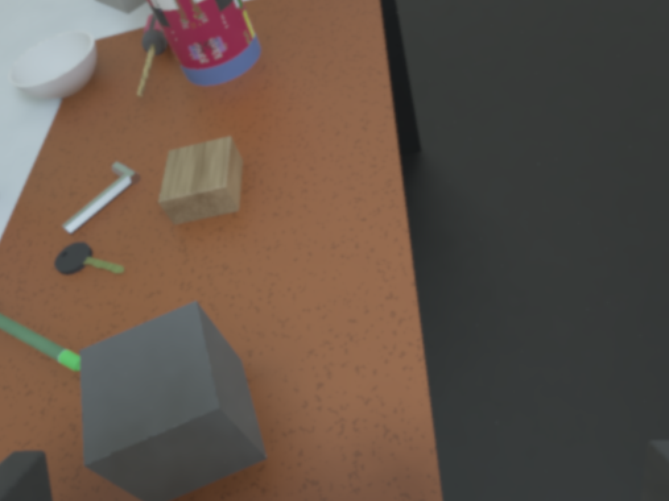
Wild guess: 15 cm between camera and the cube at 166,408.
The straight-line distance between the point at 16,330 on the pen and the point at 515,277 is 113 cm.
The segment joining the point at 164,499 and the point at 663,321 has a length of 116 cm.
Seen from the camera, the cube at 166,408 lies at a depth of 23 cm.
